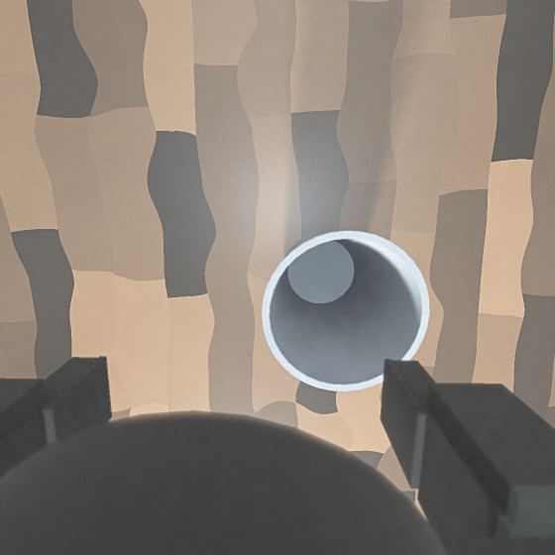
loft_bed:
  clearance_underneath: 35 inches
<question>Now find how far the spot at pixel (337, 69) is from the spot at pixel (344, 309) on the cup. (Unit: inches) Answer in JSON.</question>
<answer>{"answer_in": 5.5}</answer>
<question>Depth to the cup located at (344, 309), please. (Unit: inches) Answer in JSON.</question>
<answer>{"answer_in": 9.2}</answer>
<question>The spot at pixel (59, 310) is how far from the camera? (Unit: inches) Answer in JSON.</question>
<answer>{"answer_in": 10.1}</answer>
